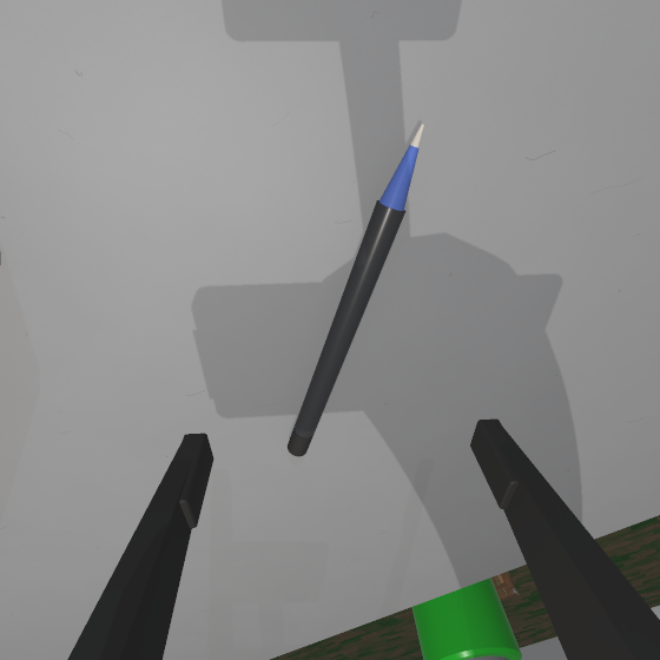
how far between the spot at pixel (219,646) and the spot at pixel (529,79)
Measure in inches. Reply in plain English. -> Measured point to point, the spot at pixel (219,646) and the spot at pixel (529,79) are 17 inches apart.
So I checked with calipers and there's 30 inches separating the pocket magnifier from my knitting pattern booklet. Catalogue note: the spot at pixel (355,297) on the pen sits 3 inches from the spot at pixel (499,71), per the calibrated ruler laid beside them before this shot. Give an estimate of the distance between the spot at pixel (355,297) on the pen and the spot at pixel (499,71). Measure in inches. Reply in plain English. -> Going straight from the spot at pixel (355,297) on the pen to the spot at pixel (499,71) covers 3 inches.
